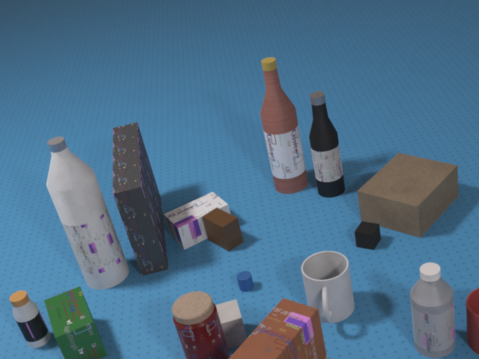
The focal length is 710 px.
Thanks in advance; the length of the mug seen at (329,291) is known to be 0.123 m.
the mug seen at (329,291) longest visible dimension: 0.123 m.
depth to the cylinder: 1.313 m.
